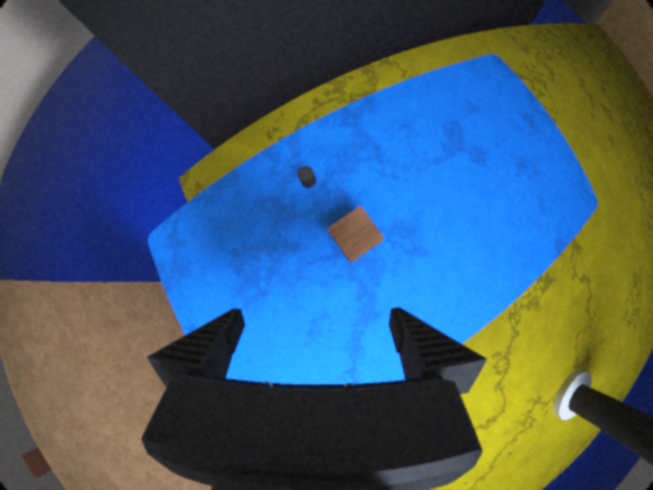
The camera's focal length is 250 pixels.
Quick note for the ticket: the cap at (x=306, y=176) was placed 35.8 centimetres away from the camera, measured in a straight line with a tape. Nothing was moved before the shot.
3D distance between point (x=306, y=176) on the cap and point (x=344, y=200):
7 centimetres.
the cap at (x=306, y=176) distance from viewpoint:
35.8 centimetres.
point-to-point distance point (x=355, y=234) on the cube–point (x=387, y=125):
21.6 centimetres.
